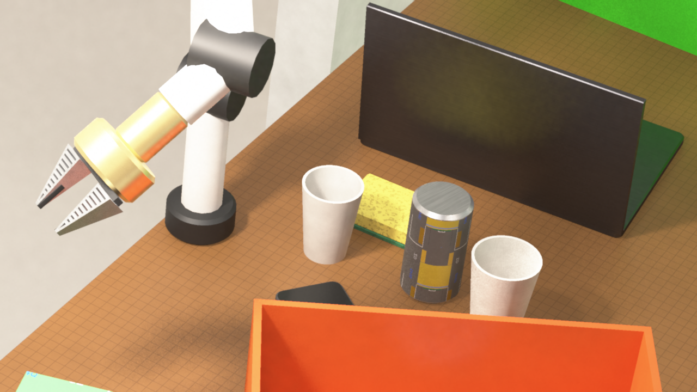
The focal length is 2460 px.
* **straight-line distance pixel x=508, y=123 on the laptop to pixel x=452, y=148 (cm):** 9
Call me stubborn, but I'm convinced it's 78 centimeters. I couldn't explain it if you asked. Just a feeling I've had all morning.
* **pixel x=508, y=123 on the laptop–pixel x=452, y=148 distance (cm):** 9
